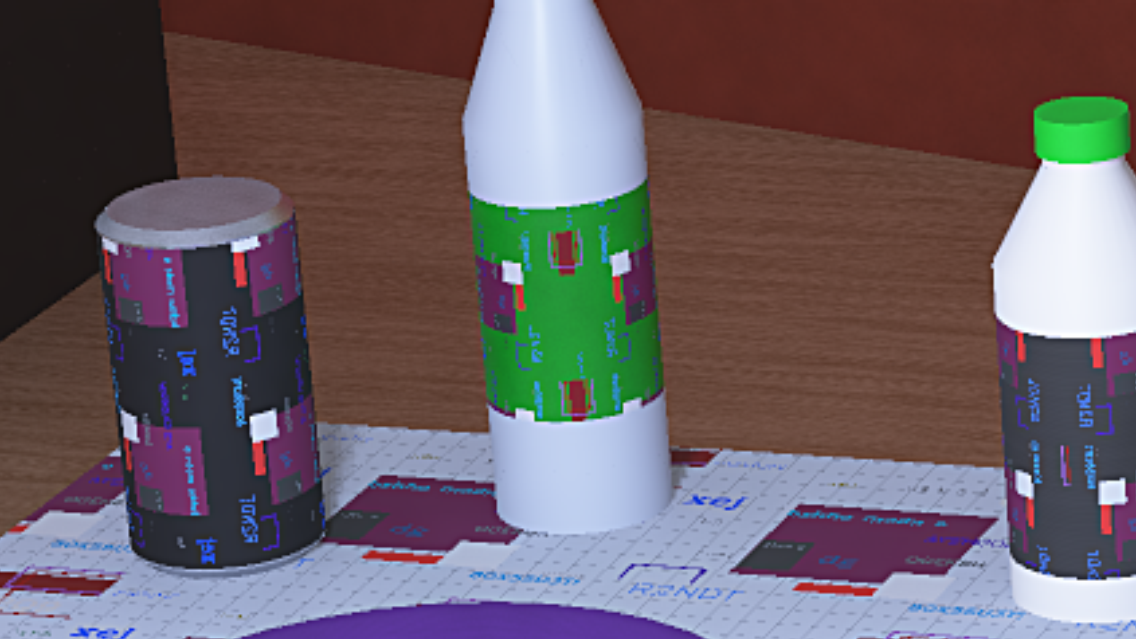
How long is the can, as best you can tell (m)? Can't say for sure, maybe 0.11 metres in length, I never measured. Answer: The span of the can along its longest direction is 0.13 metres.
